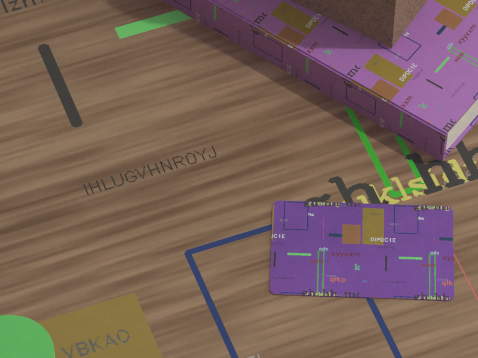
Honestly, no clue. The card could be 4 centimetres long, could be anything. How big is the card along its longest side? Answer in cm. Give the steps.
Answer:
Distance ≈ 125.2 cm
Endpoints: (271, 247), (453, 254)
Size in pixels = √((453 − 271)² + (254 − 247)²) = 182 px
Focal length ≈ 2670 px
Physical size = distance × size in pixels / focal length = 125.2 × 182 / 2670 = 8.5 cm
